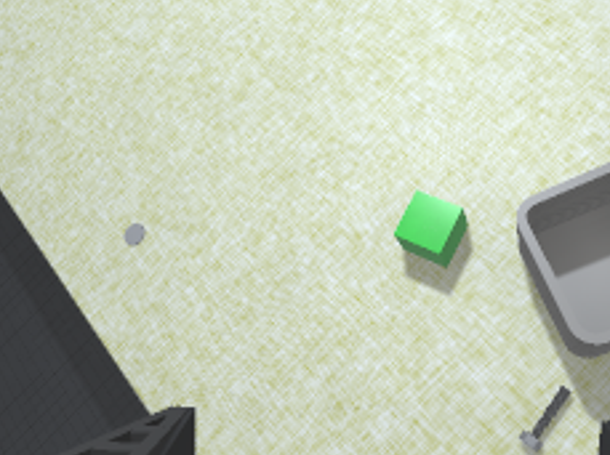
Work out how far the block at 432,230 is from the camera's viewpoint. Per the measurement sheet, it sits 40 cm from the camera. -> 40 cm
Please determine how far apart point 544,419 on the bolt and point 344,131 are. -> 27 cm
